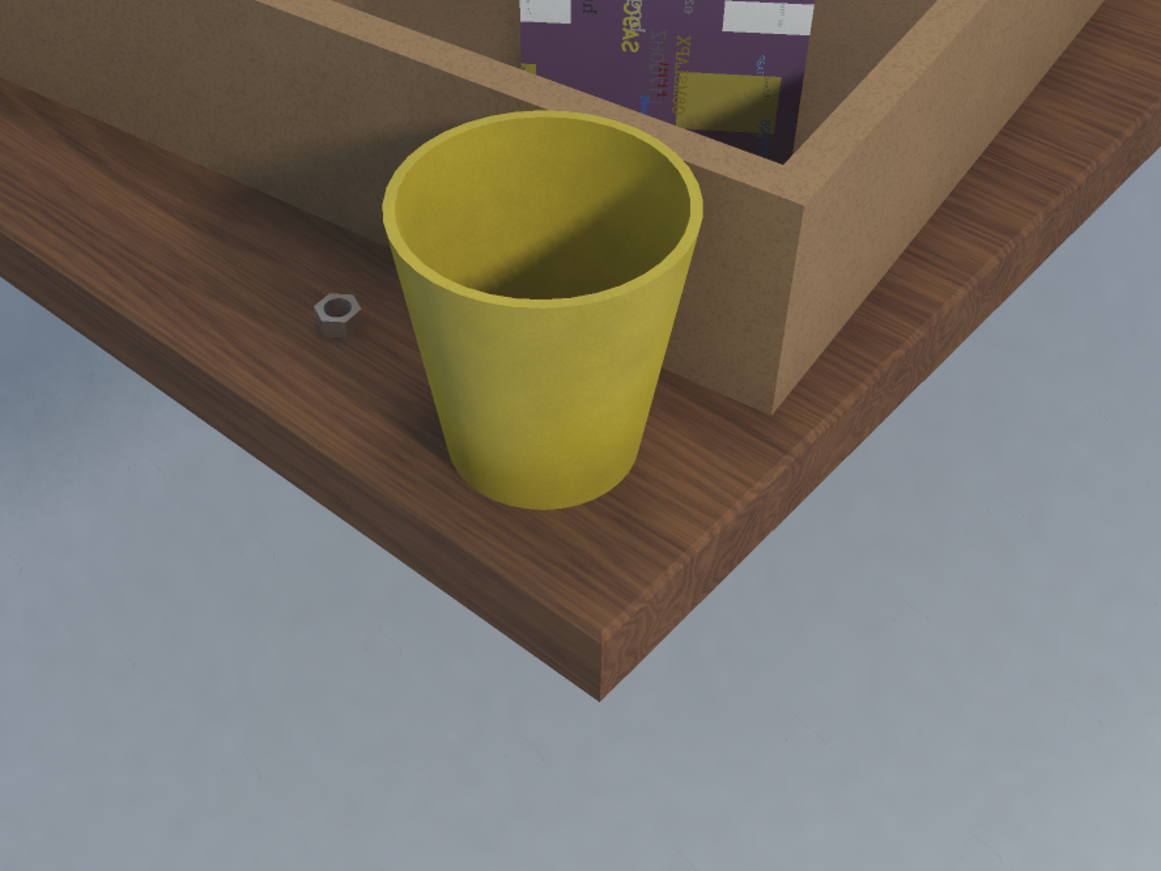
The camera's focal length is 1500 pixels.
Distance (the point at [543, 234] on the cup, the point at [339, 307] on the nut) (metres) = 0.081
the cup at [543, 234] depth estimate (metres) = 0.416
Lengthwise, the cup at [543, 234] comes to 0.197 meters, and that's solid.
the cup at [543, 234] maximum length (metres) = 0.197
